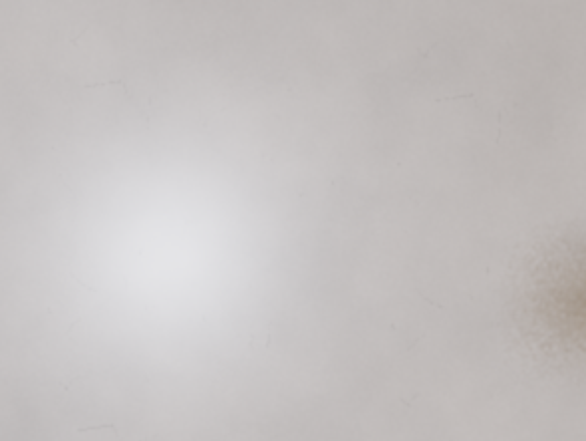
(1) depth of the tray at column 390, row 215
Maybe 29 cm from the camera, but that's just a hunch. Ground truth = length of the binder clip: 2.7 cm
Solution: 32.4 cm
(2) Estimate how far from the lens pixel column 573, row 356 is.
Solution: 32.2 cm
